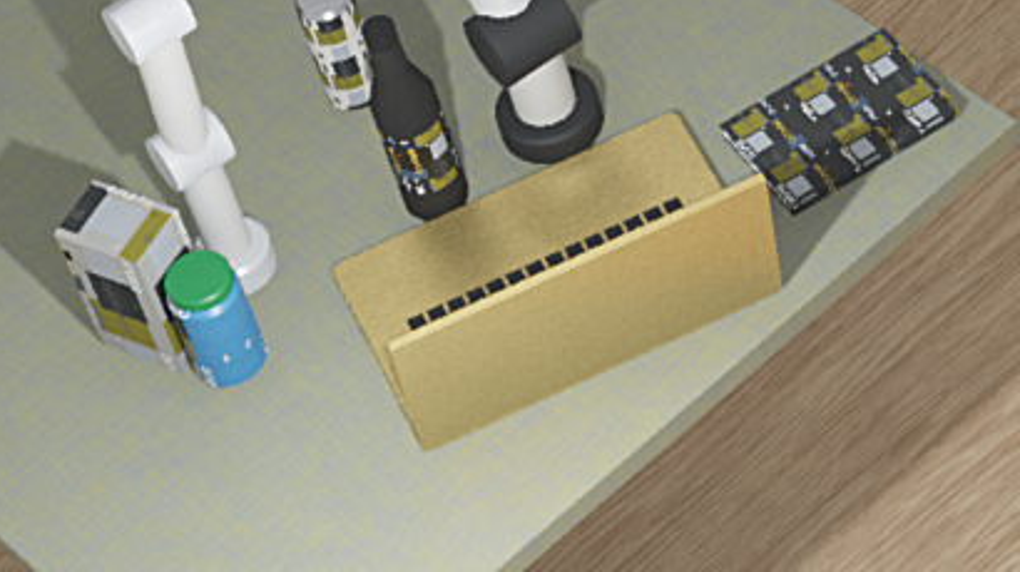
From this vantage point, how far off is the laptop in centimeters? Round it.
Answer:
414
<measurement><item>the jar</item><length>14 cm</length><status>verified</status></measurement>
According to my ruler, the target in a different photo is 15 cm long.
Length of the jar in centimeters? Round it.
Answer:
14
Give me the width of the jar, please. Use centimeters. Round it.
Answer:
7
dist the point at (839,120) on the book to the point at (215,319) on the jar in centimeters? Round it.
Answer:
63
